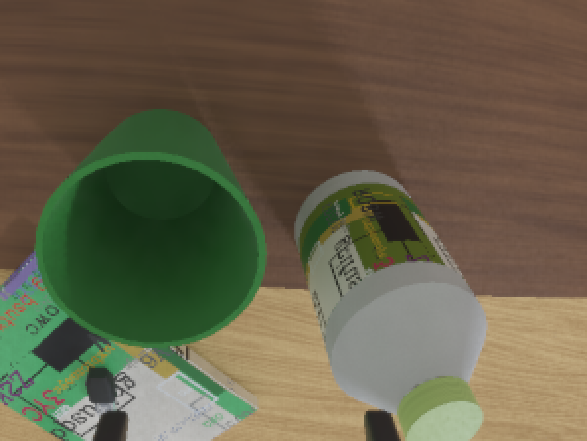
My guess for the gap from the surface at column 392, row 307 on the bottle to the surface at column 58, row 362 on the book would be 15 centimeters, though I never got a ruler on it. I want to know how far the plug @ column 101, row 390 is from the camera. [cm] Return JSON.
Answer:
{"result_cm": 32.7}
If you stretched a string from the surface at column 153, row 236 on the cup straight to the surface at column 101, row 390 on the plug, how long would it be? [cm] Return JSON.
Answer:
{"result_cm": 11.1}
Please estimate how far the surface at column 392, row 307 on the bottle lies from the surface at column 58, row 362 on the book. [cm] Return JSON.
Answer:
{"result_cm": 21.9}
